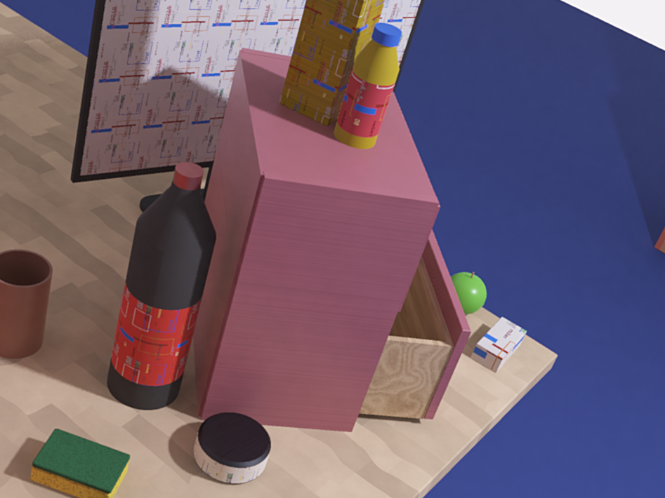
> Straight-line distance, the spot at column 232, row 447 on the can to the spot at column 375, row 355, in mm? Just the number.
197
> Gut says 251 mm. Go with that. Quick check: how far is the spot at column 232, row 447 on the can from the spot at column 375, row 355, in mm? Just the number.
197
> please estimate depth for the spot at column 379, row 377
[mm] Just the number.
1264
